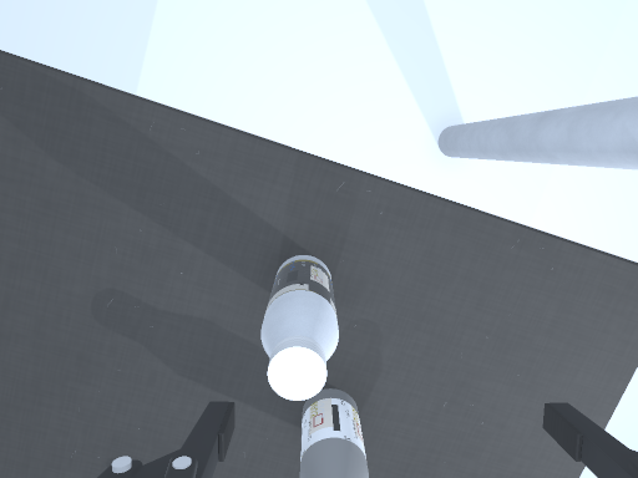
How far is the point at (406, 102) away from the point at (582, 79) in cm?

Approximately 50 cm.

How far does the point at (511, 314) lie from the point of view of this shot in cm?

It's roughly 37.1 cm from the lens.

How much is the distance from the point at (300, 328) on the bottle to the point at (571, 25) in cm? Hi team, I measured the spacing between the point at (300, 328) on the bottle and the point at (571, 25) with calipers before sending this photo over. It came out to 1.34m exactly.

Based on your figure, 134 cm.

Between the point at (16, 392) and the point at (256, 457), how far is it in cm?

I get 22.1 cm.

